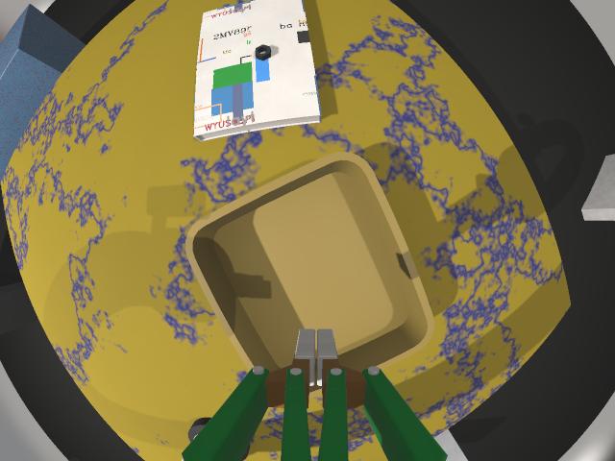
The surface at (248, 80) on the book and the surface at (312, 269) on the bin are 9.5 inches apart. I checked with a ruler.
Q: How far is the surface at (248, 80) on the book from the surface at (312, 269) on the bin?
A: 9.5 inches
